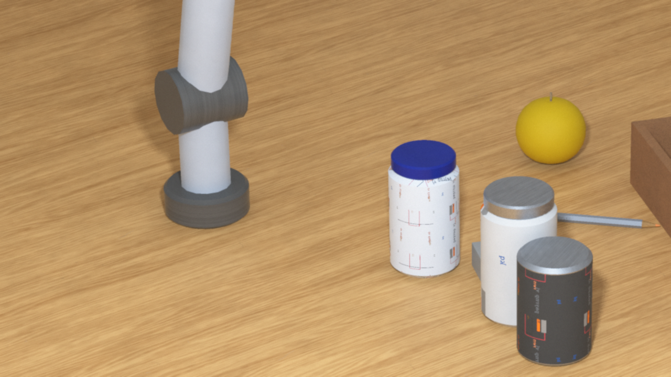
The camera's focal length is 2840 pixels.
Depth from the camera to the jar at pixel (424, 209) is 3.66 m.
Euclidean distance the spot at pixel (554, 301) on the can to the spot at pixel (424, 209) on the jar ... 0.28 m
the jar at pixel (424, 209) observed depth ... 3.66 m
